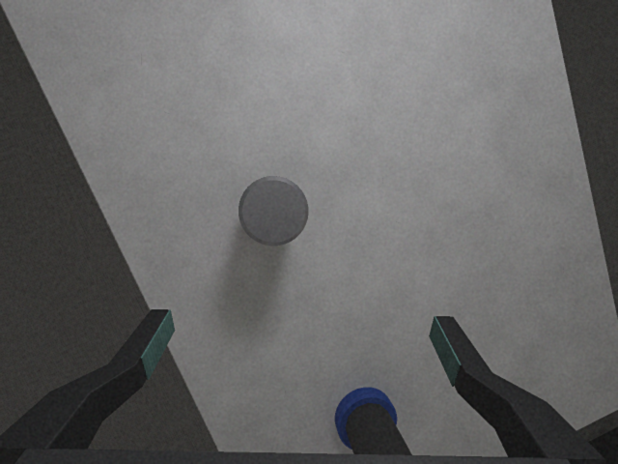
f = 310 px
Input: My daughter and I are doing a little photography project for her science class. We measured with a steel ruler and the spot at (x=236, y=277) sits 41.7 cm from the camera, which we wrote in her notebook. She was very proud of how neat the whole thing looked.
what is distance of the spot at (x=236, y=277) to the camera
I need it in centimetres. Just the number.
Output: 41.7
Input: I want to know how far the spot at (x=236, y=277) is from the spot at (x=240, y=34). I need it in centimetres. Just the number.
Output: 30.3
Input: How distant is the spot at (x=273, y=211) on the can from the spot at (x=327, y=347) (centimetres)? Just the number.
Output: 24.9
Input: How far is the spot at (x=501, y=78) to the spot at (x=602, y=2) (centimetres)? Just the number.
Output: 158.1
